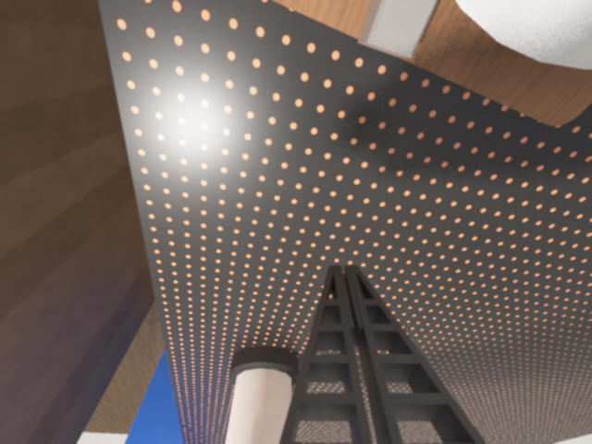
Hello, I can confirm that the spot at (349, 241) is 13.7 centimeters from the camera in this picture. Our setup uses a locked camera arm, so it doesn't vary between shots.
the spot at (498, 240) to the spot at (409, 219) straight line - 5.9 centimeters
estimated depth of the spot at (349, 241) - 13.7 centimeters
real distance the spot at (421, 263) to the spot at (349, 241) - 5.2 centimeters
